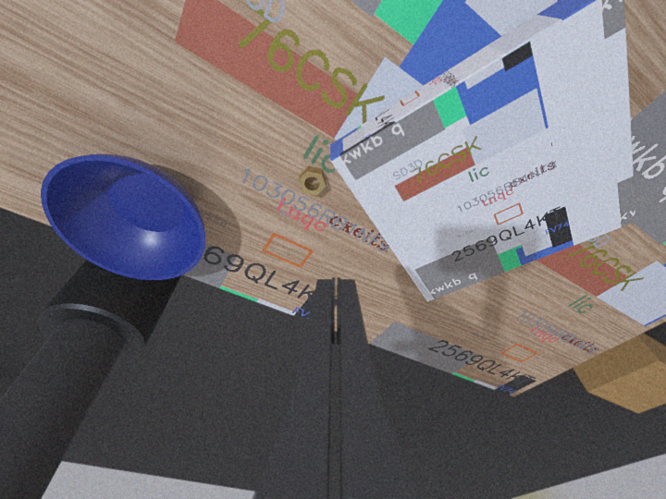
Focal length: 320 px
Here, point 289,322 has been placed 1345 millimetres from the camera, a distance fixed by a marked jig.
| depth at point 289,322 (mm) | 1345 |
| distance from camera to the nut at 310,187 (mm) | 162 |
